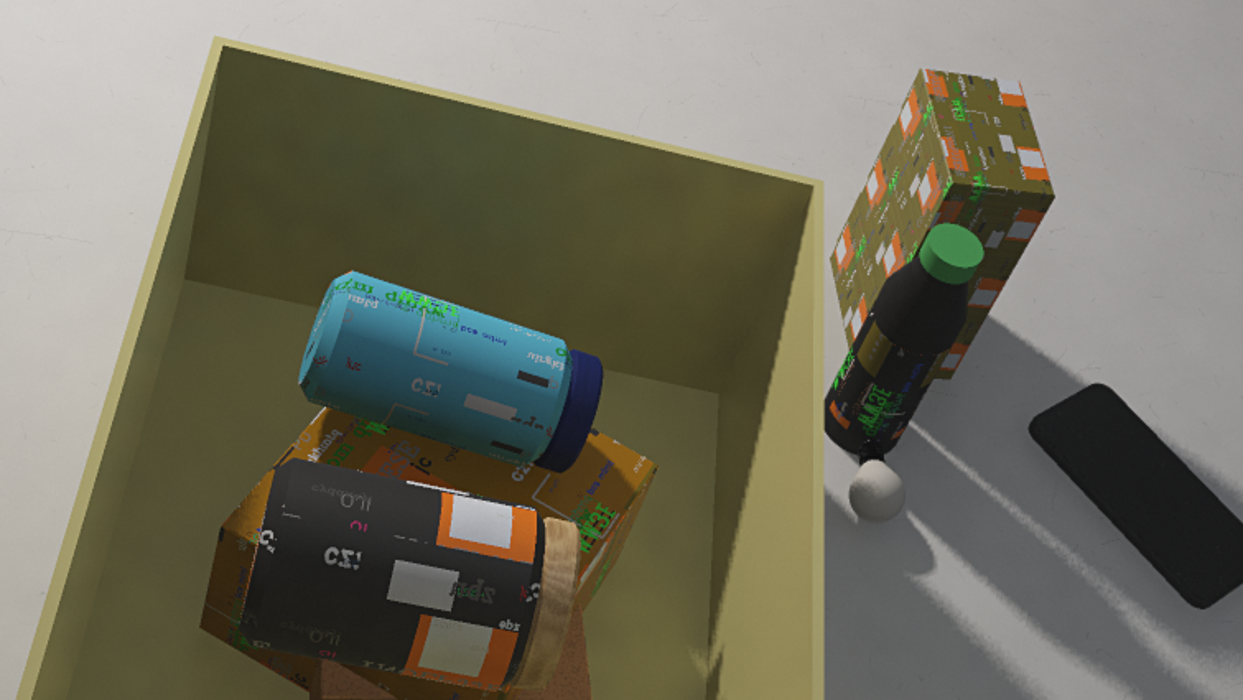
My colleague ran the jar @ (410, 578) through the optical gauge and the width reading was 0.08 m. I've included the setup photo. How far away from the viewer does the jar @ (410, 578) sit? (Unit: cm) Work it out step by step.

Real size = 8.0 cm, as given
Edge pixels: (394, 672), (432, 486)
Size in pixels = √((432 − 394)² + (672 − 486)²) = 190 px
Focal length ≈ 2150 px
Distance = focal length × real size ÷ size in pixels = 2150 × 8.0 ÷ 190 = 90.5 cm
